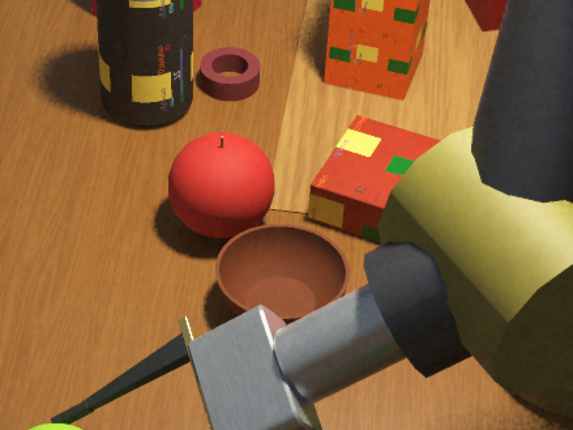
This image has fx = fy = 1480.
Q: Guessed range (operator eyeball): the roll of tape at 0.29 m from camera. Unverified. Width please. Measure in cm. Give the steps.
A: Distance ≈ 128.6 cm
Opposite edges: (200, 74), (259, 74)
Apparent span = 259 − 200 = 59 px
Actual span = distance × apparent span ÷ focal length = 128.6 × 59 ÷ 1480 = 5.1 cm
